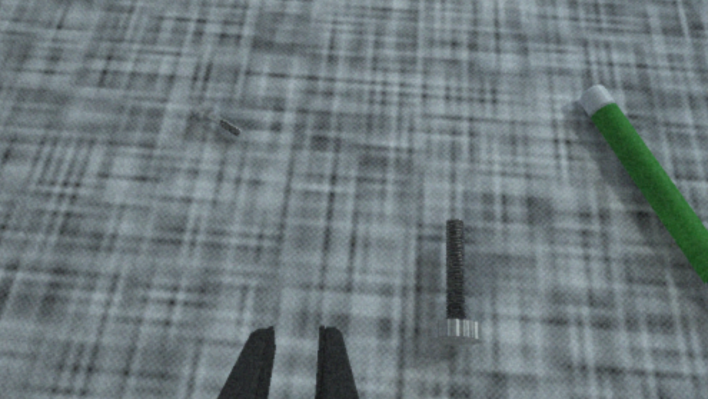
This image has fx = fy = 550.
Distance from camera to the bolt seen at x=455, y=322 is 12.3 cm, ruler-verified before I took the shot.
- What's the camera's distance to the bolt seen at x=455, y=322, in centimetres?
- It's 12.3 cm away.
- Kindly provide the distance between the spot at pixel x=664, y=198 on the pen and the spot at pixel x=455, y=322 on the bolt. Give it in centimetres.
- I get 6.6 cm.
